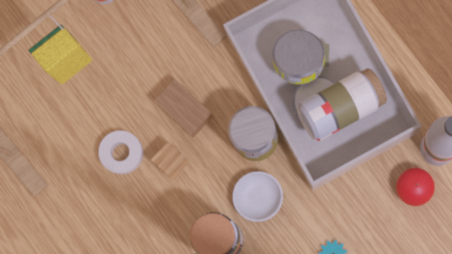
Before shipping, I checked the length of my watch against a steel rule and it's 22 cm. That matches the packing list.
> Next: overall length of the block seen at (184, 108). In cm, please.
9 cm
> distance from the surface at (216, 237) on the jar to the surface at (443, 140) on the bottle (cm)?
37 cm
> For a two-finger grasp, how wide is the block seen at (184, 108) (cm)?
5 cm
